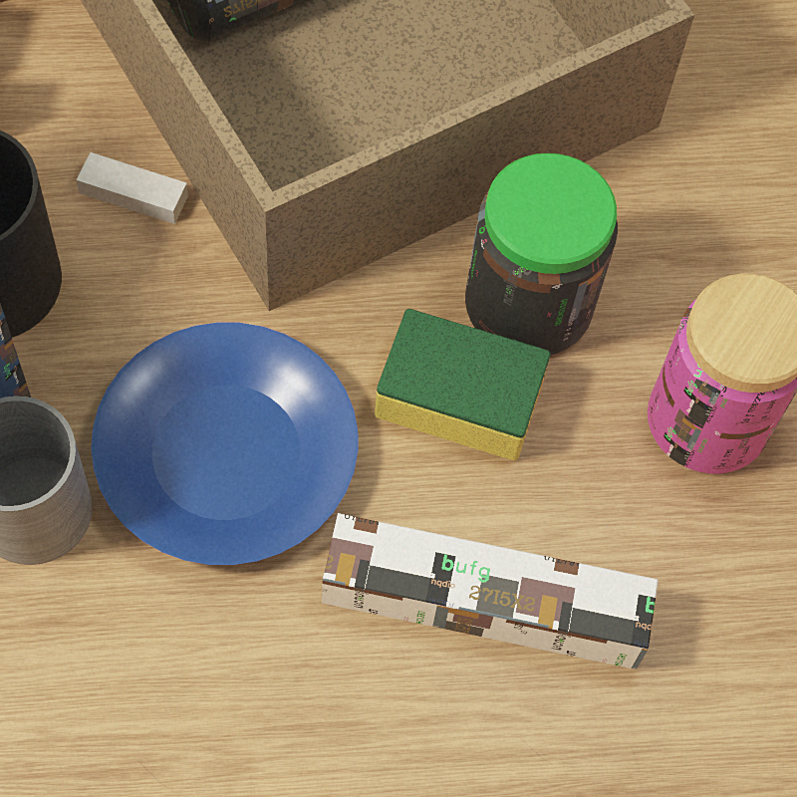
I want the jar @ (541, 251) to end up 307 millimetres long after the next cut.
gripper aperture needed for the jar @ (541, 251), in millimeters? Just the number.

80

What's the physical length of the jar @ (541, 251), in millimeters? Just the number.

118

